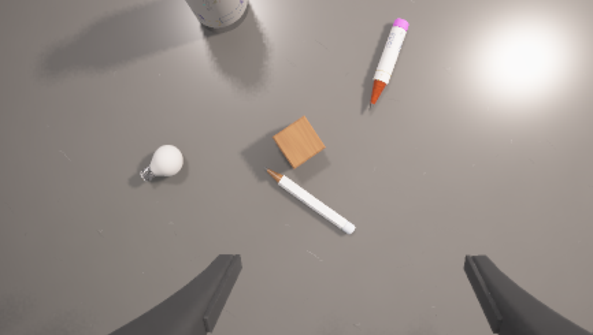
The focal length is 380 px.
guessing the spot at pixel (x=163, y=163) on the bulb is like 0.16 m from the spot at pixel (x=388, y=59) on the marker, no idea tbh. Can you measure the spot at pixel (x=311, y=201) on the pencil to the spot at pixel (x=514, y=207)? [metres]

Roughly 0.21 m

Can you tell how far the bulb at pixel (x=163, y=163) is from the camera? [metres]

Roughly 0.31 m

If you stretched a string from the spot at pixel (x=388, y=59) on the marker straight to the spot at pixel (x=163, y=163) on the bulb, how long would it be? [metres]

Roughly 0.22 m

